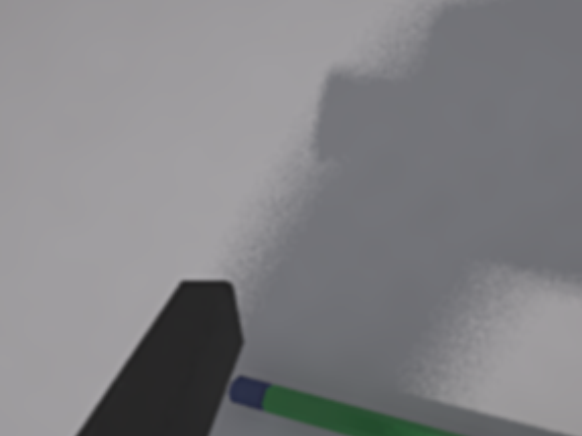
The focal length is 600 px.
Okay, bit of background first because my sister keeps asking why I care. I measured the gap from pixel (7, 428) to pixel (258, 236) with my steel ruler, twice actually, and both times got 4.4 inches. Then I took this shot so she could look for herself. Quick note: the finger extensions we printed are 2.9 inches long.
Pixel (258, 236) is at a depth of 9.3 inches.
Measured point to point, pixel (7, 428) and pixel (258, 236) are 4.4 inches apart.
